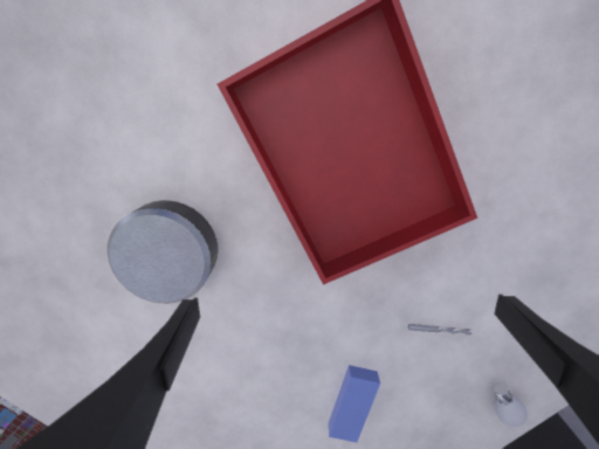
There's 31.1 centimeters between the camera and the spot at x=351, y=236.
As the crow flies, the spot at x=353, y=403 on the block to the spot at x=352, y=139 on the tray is 25.6 centimeters.
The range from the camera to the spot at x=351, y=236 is 31.1 centimeters.
